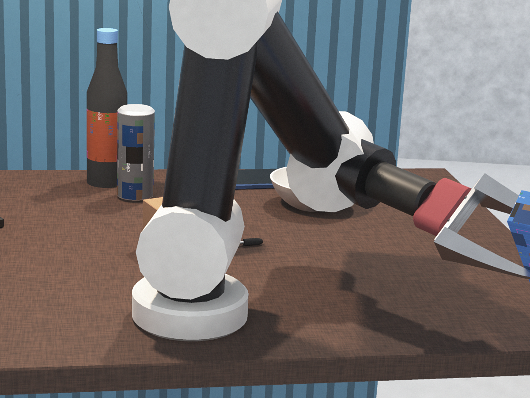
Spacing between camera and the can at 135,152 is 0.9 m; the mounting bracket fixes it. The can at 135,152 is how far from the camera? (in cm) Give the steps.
Depth: about 90.0 cm (your figure)
There's nothing to calculate: the depth is 90.0 cm.
